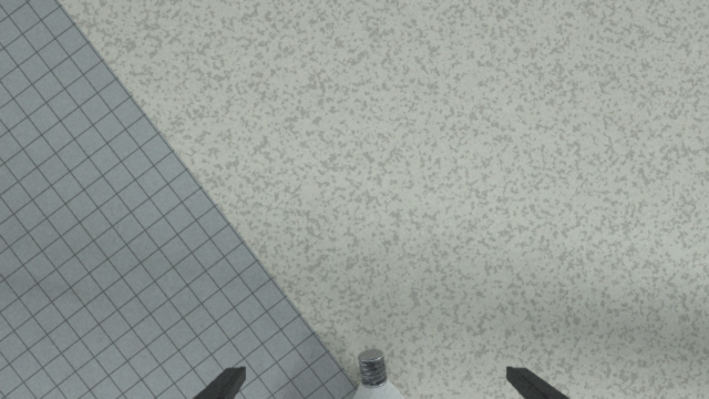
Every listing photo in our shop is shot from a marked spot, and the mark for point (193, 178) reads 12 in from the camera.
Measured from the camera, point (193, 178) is 12 in away.
